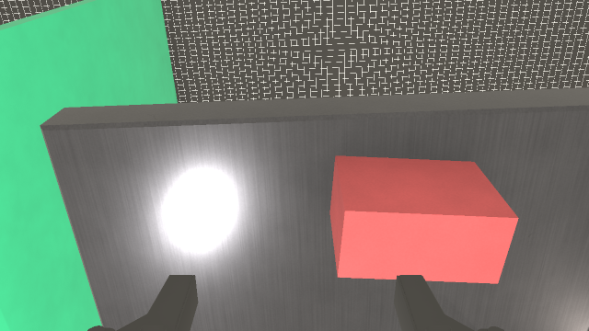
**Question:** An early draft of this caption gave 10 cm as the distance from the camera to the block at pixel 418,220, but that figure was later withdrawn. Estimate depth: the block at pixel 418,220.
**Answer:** It's about 18 cm away.

